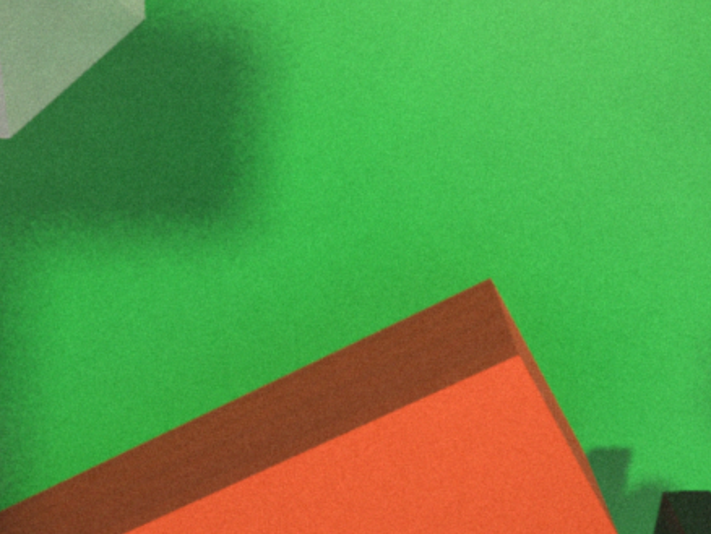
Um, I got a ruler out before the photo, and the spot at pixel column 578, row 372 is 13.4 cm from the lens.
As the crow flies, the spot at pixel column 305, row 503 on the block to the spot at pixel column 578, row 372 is 5 cm.
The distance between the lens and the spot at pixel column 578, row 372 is 13.4 cm.
